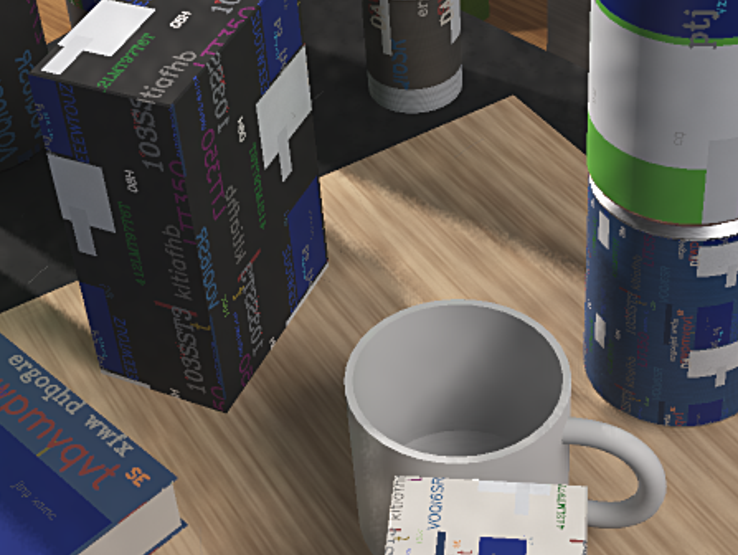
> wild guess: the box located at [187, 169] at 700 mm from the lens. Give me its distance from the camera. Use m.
0.601
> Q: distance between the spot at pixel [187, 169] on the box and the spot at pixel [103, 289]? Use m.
0.093
